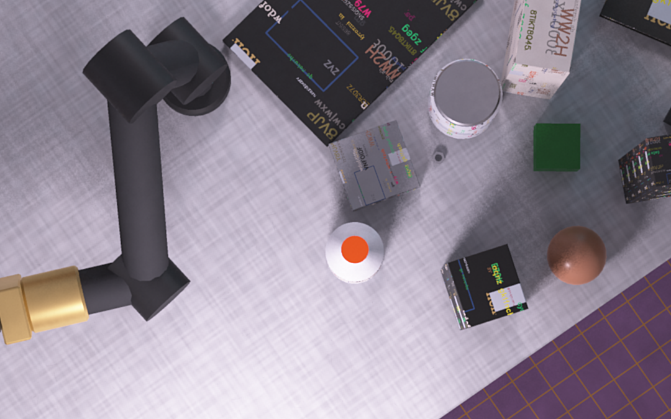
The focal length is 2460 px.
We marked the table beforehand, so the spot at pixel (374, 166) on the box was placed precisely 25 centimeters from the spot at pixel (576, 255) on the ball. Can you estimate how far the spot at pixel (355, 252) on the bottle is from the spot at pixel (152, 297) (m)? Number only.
0.22

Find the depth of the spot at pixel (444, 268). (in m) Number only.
2.68

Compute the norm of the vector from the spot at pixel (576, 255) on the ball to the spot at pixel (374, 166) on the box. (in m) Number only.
0.25

